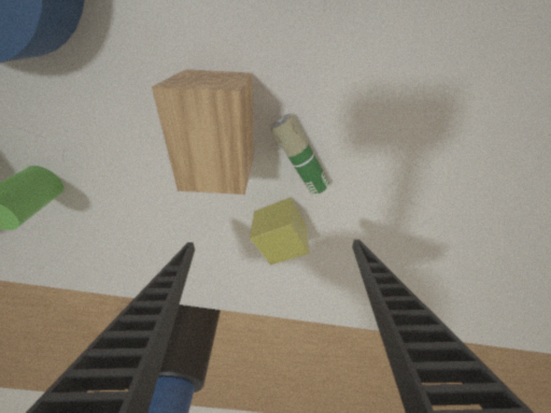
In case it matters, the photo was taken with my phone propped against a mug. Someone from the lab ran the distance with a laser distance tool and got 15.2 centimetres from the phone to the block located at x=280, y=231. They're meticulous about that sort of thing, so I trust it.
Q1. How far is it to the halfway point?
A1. 7.6 centimetres

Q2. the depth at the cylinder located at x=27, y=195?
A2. 14.8 centimetres

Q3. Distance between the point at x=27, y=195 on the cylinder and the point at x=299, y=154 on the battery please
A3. 16.7 centimetres

